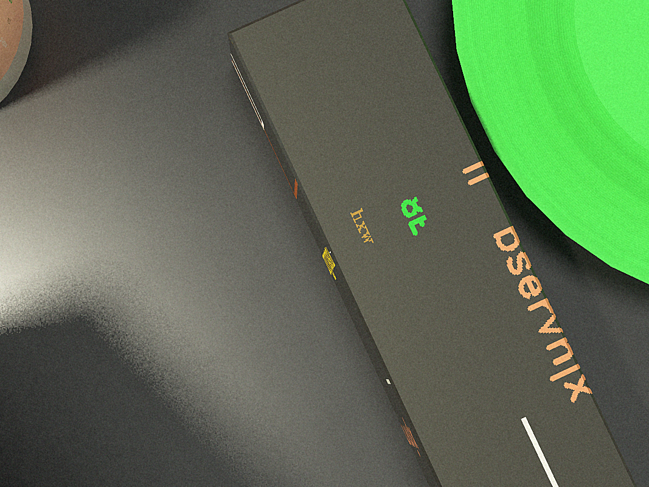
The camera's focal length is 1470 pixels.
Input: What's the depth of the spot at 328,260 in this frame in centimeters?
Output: 39.9
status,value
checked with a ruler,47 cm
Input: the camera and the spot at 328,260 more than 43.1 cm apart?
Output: Yes.
